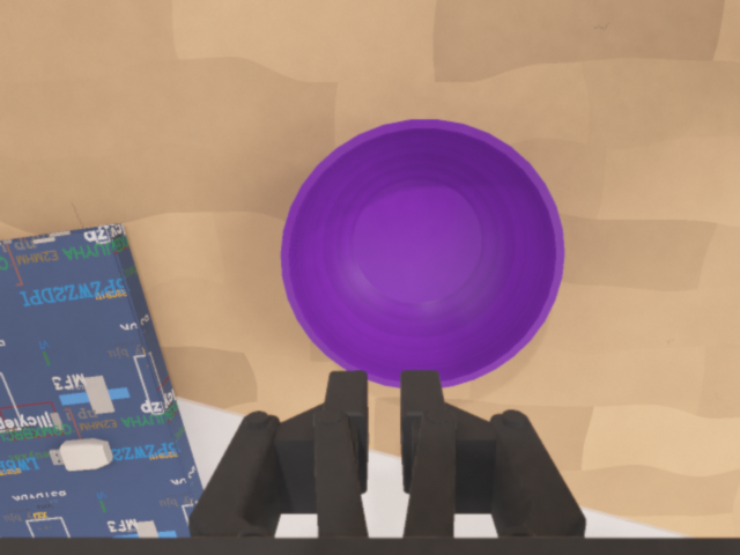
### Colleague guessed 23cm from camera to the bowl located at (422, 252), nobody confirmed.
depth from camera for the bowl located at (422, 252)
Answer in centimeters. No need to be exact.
22cm

